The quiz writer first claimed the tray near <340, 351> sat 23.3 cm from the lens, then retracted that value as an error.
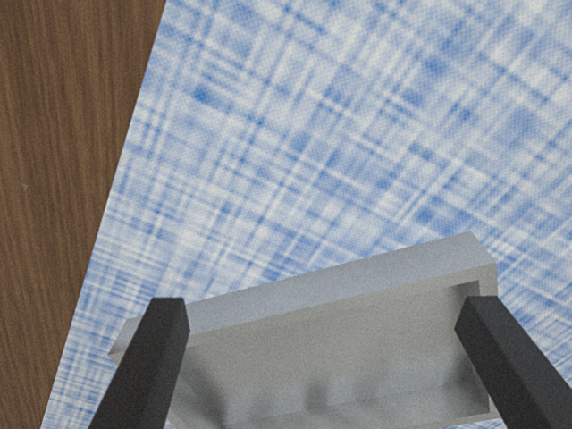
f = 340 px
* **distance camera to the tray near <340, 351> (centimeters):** 20.4
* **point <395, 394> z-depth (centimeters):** 22.4
